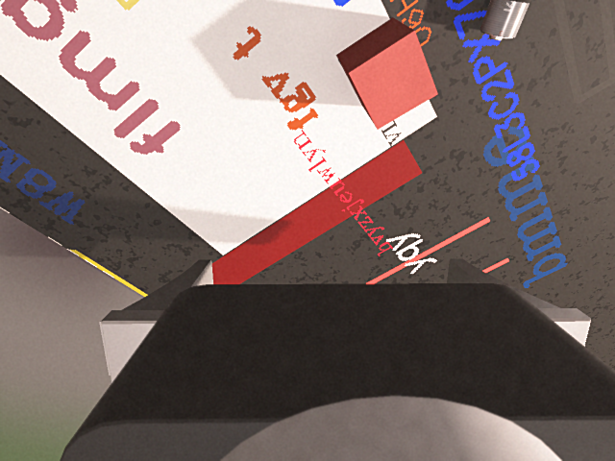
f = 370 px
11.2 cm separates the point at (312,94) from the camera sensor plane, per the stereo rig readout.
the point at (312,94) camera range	11.2 cm
